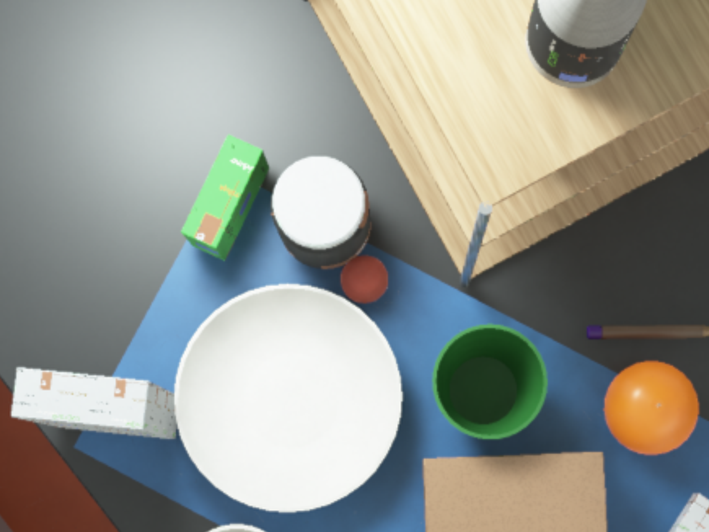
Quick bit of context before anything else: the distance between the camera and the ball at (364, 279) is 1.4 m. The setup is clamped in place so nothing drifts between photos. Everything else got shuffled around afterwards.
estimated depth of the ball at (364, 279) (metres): 1.4
